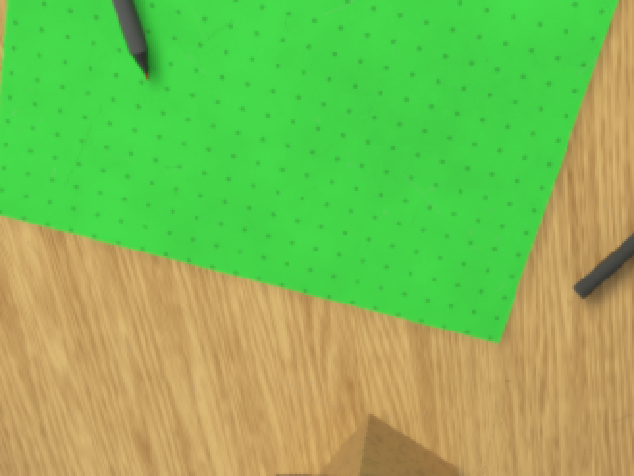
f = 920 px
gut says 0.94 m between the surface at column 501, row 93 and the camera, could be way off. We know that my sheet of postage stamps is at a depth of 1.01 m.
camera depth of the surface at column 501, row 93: 0.35 m
